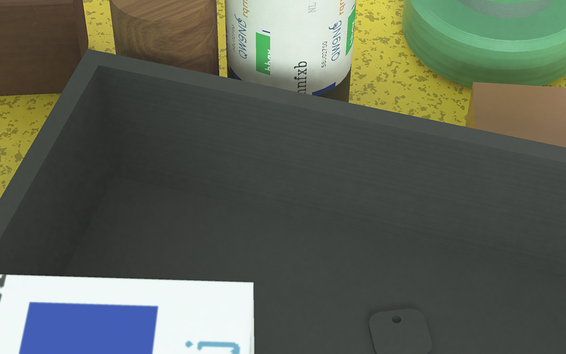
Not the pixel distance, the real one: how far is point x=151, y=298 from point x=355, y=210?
The distance is about 11.7 inches.

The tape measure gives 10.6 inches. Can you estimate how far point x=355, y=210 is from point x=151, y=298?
I get 10.6 inches.

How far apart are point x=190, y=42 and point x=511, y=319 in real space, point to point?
6.7 inches

